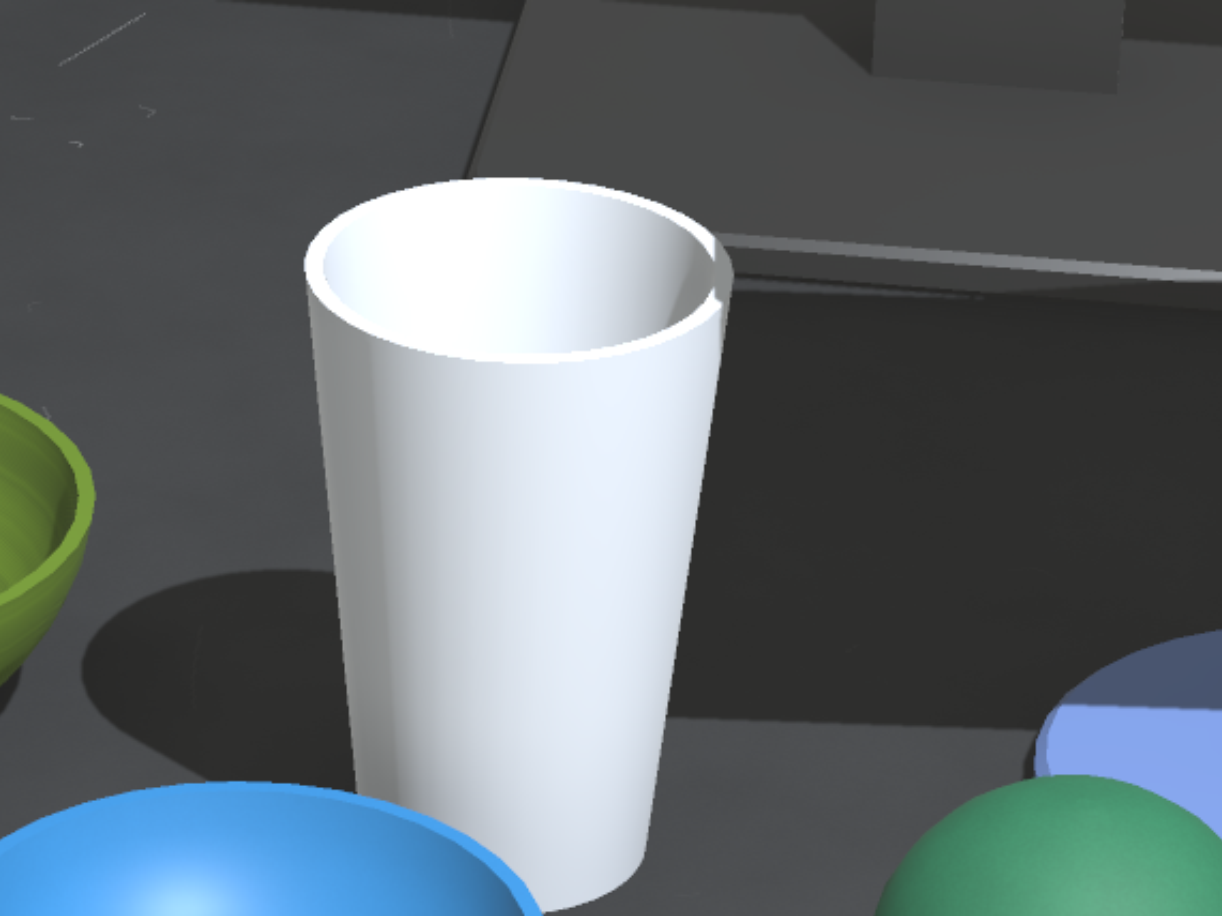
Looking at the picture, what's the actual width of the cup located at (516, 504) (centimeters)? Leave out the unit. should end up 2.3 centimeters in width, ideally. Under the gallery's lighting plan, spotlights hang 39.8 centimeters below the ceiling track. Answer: 6.1
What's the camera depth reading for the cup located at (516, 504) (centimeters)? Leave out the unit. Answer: 93.4
